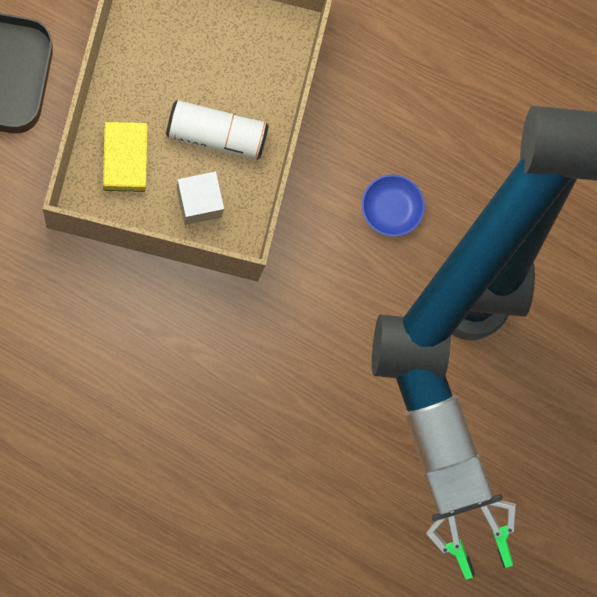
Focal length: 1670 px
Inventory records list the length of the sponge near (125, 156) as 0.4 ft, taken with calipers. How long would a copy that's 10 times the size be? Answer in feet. 4 ft
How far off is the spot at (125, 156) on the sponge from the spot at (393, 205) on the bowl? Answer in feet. about 1.6 ft
